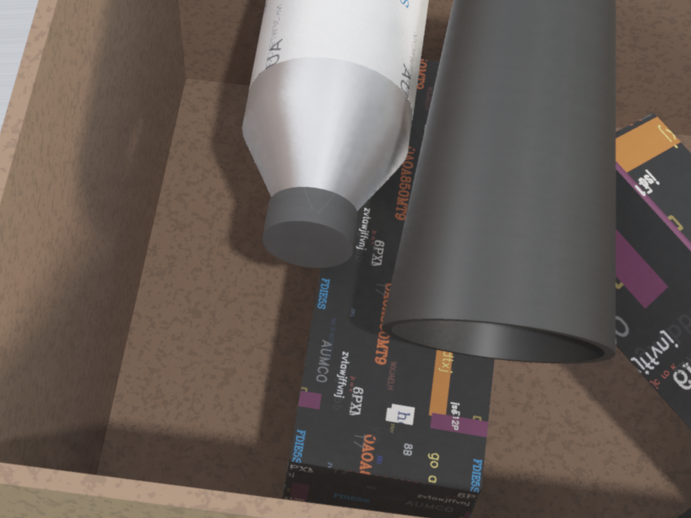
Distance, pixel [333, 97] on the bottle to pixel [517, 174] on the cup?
9.6 centimeters
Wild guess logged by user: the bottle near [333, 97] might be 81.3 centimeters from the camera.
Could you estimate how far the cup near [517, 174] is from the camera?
50.2 centimeters
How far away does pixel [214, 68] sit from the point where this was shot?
77.2 centimeters
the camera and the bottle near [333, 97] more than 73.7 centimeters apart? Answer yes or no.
no
